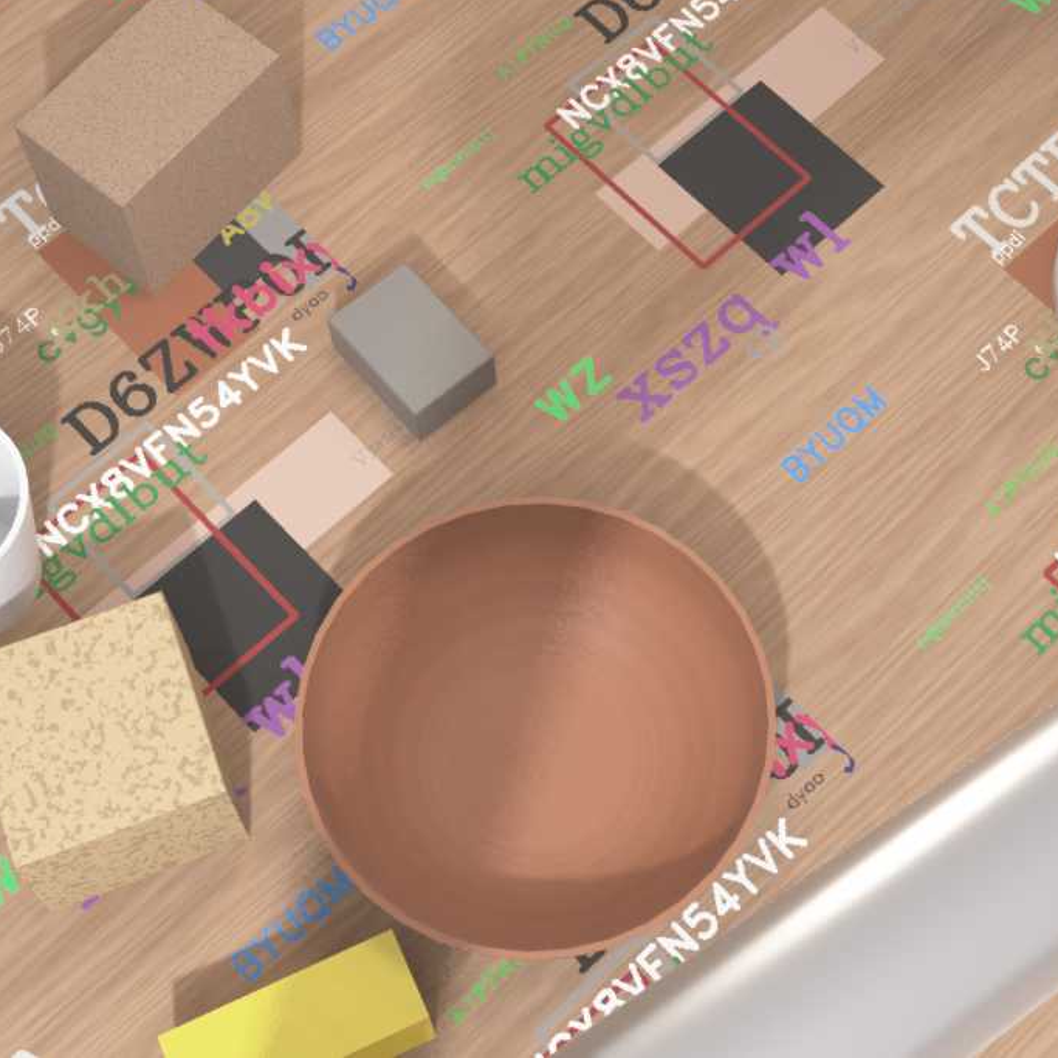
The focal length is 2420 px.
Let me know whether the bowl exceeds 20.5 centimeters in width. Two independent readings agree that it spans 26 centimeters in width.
Yep
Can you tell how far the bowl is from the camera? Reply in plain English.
The camera depth at the bowl is 137.8 centimeters.
